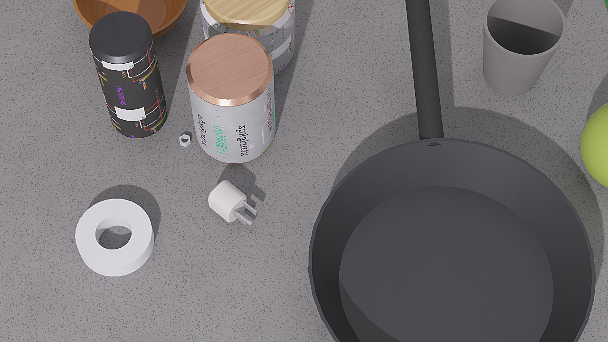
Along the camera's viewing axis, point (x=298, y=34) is 112.2 cm out.
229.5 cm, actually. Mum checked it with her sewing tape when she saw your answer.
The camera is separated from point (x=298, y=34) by 229.5 cm.
